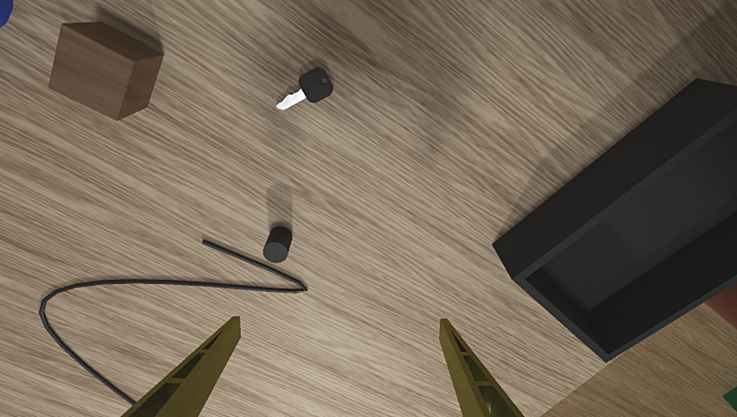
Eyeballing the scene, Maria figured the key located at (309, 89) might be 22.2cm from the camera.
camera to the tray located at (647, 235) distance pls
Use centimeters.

30.9cm

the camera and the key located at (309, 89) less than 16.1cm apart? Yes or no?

no

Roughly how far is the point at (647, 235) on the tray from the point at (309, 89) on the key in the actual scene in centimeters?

27.9cm

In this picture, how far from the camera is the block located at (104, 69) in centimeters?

21.4cm

